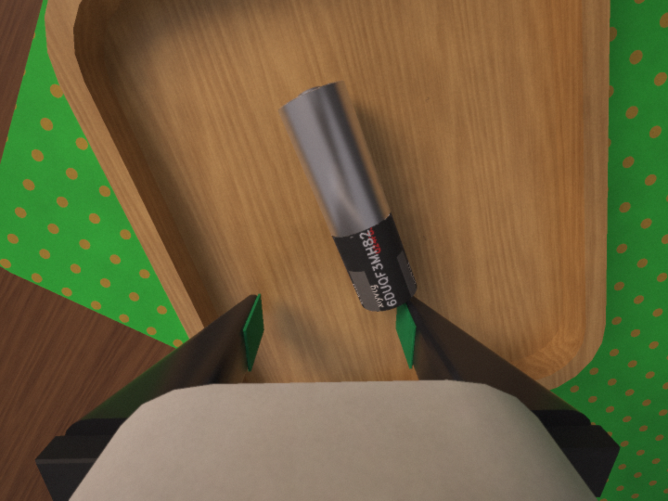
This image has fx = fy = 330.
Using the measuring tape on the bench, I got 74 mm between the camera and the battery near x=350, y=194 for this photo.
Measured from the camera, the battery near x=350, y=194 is 74 mm away.
